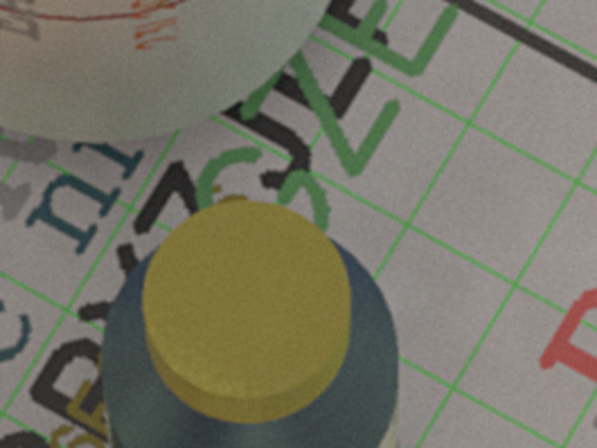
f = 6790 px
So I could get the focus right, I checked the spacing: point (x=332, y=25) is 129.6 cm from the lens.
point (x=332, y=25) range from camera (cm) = 129.6
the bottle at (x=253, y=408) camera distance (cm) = 116.2
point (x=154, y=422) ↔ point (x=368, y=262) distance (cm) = 11
